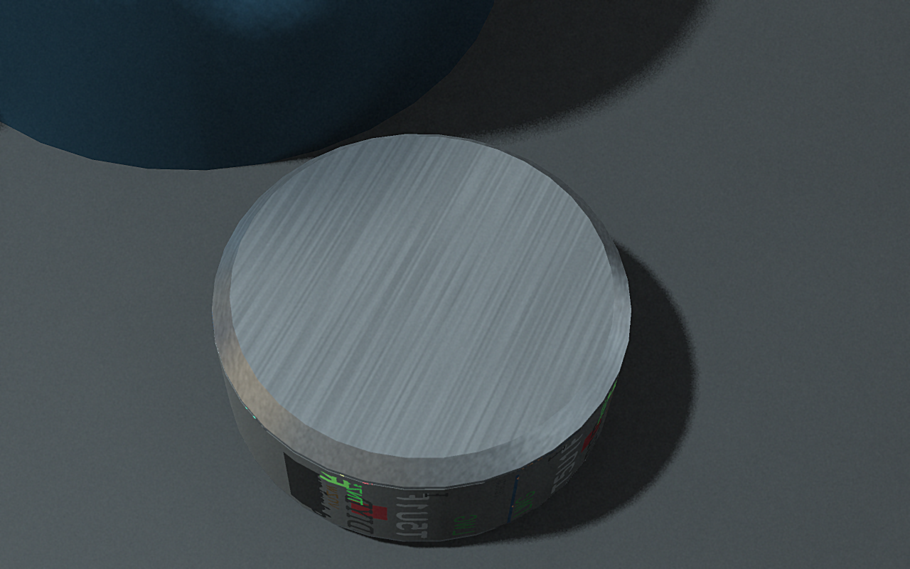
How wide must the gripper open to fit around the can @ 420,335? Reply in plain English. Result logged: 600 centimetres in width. About 8.3 centimetres, going by the photo. Is 600 centimetres a typo?
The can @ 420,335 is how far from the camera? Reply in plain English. The camera is 23.8 centimetres from the can @ 420,335.
